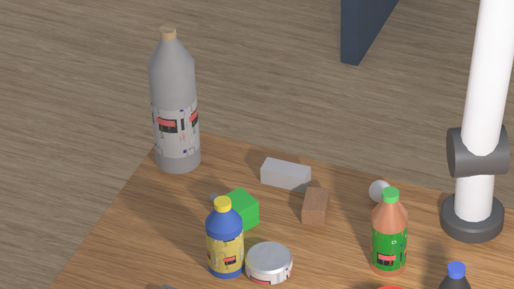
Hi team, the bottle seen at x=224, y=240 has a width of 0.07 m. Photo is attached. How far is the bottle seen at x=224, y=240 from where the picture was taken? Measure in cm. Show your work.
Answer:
True span = 7.0 cm (from the question)
Opposite edges: (206, 238), (242, 236)
Apparent span = √((242 - 206)² + (238 - 236)²) = 36 px
Focal length ≈ 1570 px
Distance from the camera = focal length · true span / apparent span = 1570 · 7.0 / 36 = 305.3 cm
